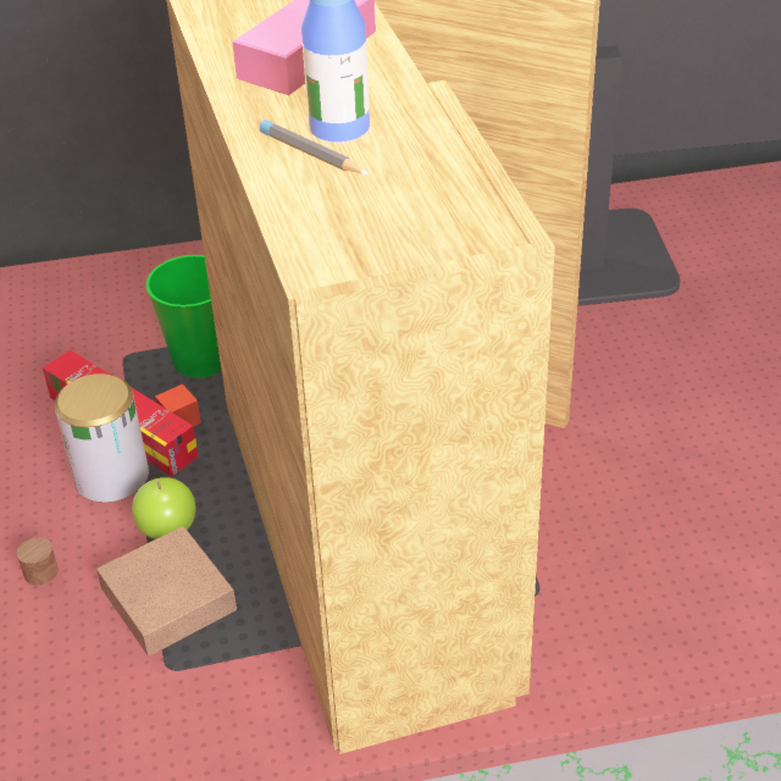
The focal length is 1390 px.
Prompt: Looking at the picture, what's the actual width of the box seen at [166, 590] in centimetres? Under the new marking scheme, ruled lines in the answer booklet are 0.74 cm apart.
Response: About 9 centimetres

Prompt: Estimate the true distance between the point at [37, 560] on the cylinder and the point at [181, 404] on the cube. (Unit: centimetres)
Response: About 23 centimetres

